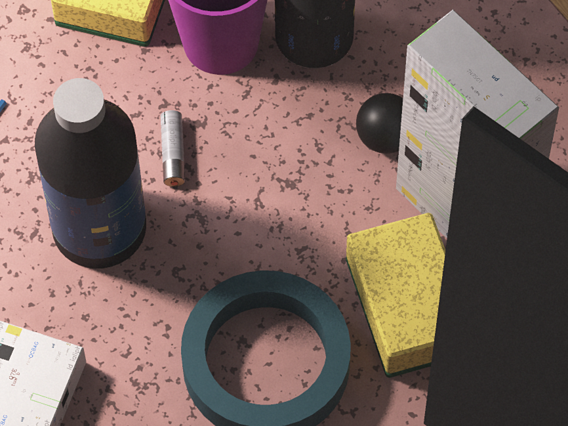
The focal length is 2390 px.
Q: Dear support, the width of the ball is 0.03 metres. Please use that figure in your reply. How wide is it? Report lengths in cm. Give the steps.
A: Actual size ~ 3.0 cm (as stated)
So the width is 3.0 cm.
